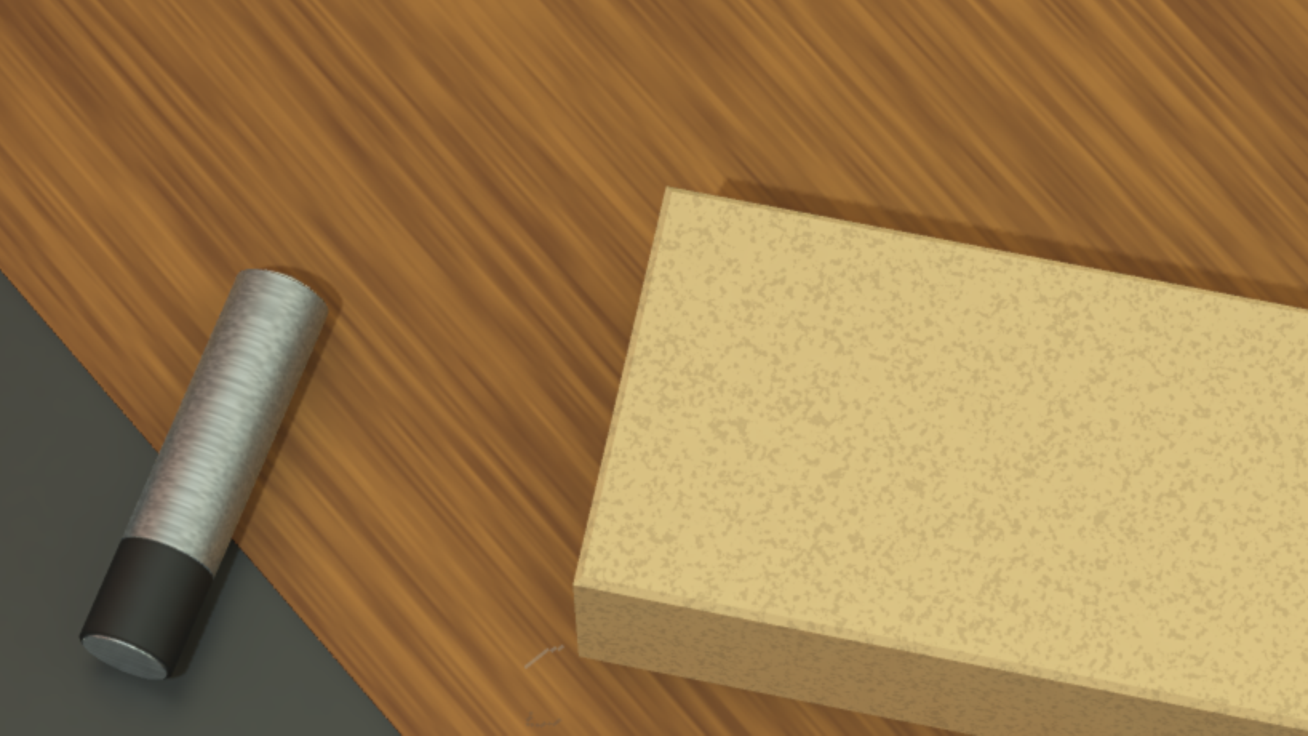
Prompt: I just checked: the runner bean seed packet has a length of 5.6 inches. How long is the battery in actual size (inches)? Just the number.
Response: 1.8

